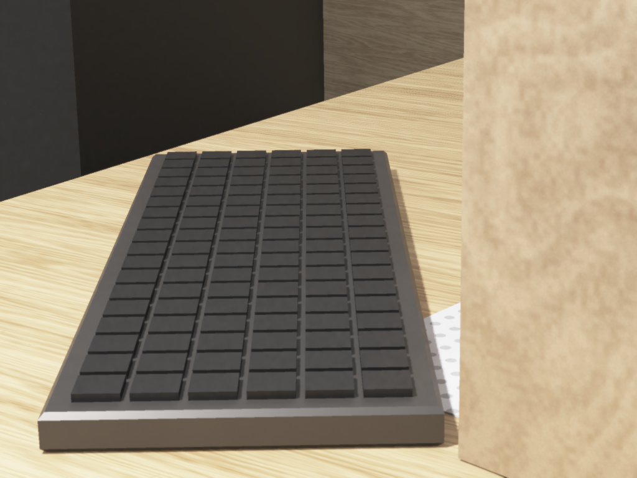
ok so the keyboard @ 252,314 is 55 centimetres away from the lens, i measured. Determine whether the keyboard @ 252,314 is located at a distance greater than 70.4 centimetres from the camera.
no
